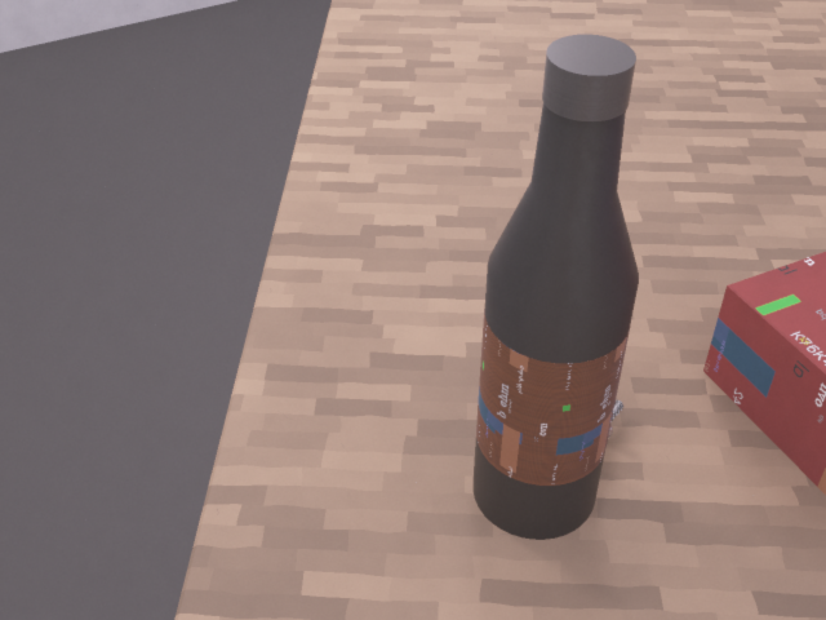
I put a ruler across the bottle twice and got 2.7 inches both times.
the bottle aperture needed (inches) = 2.7
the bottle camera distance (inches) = 17.5
